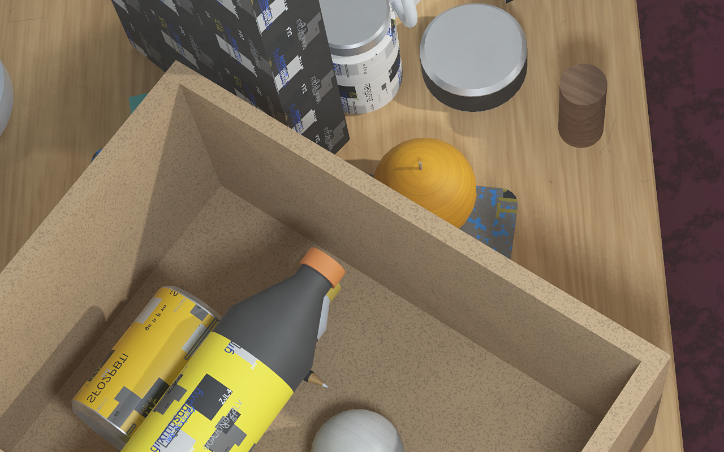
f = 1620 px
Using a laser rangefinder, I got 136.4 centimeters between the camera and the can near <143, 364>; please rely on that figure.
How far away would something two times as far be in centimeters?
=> 272.8 centimeters
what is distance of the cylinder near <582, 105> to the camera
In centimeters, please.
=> about 148.1 centimeters
